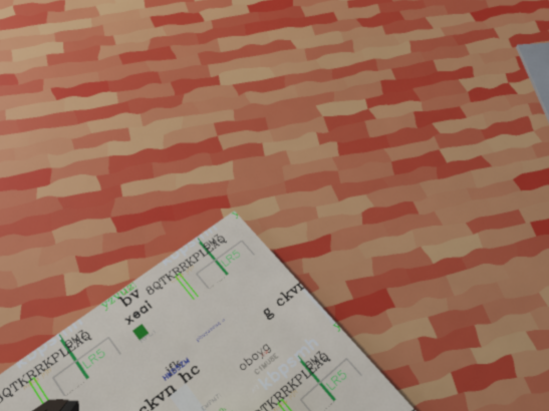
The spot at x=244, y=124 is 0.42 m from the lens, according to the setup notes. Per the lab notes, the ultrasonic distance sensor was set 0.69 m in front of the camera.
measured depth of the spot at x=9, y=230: 0.374 m
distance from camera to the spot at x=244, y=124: 0.42 m
